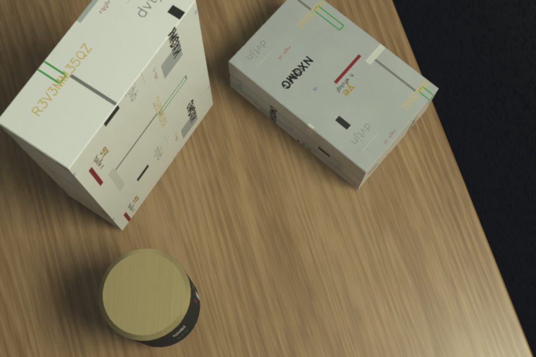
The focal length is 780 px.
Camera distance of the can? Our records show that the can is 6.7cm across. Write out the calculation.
Actual size ~ 6.7 cm (from the question)
Endpoints: (134, 340), (166, 254)
Size in pixels = sqrt((166 - 134)**2 + (340 - 254)**2) = 92 px
Depth = focal length * actual size / size in pixels = 780 * 6.7 / 92 = 56.8 cm
